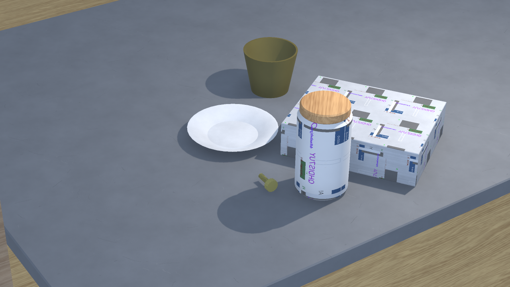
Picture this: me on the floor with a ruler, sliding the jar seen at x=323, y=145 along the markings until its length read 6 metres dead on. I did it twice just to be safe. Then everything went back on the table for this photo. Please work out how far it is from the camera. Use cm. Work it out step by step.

6 metres can't be right, so I'll go by the picture.
True size ≈ 15.8 cm
Endpoints: (321, 200), (325, 90)
Size in pixels = sqrt((325 - 321)^2 + (200 - 90)^2) = 110 px
Focal length ≈ 1030 px
Depth = focal length * true size / size in pixels = 1030 * 15.8 / 110 = 147.9 cm
